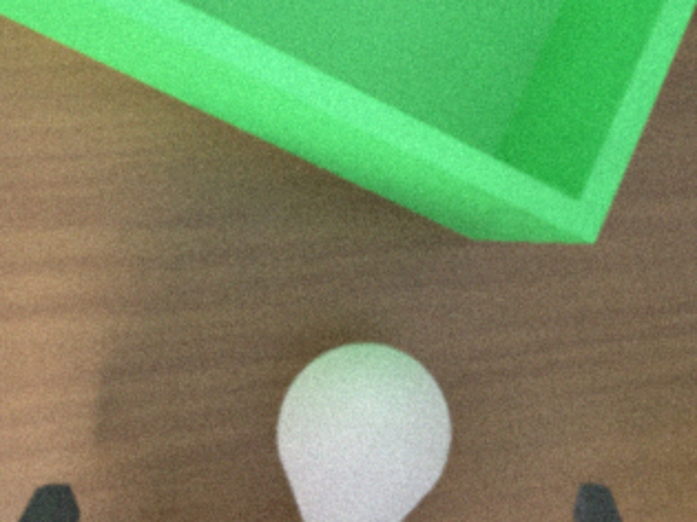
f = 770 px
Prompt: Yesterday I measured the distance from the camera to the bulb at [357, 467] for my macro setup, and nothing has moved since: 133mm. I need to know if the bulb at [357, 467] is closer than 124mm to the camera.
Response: nope

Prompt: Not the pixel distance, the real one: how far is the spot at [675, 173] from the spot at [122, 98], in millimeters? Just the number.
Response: 123

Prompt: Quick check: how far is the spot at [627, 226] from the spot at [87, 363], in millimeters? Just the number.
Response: 119

